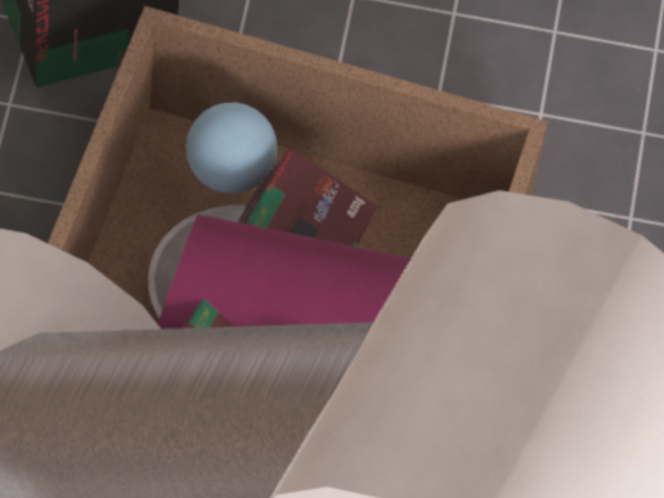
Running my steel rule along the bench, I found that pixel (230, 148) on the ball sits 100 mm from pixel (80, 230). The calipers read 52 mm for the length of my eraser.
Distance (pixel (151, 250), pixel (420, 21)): 247 mm
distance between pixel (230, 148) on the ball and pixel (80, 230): 100 mm
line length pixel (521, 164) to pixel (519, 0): 213 mm
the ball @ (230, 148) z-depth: 2027 mm
